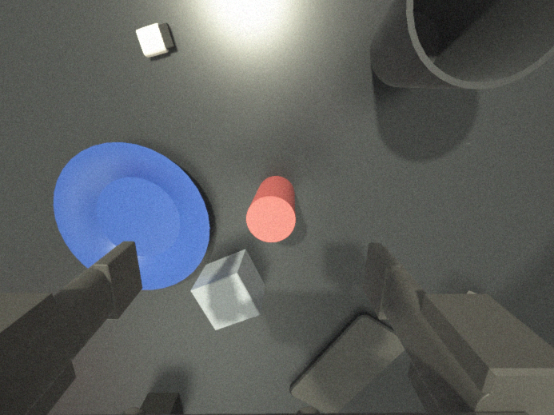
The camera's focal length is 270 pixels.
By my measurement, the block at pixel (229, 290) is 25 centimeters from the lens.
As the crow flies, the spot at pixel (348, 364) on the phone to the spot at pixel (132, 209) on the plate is 30 centimeters.
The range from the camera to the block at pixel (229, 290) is 25 centimeters.
